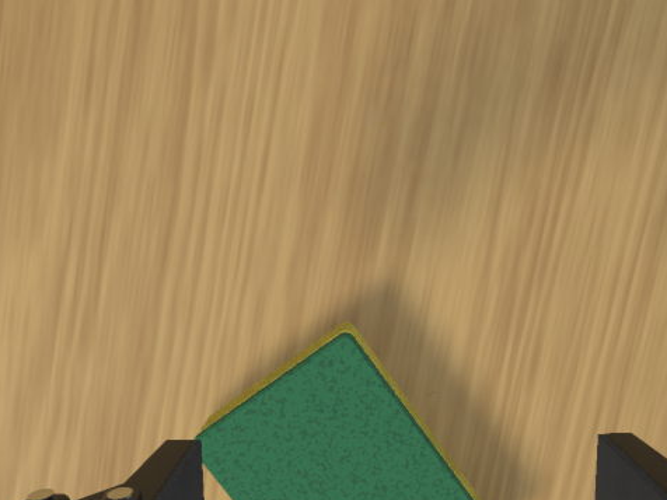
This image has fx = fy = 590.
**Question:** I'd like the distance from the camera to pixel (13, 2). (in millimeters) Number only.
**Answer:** 224

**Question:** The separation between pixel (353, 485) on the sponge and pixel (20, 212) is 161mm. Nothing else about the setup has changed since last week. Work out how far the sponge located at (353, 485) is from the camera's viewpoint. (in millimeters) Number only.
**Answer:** 208

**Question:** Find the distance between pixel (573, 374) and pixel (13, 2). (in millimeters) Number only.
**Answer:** 252

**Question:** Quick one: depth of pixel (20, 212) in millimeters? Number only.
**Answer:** 230

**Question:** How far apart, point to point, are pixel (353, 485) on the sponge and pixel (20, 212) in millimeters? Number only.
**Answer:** 161

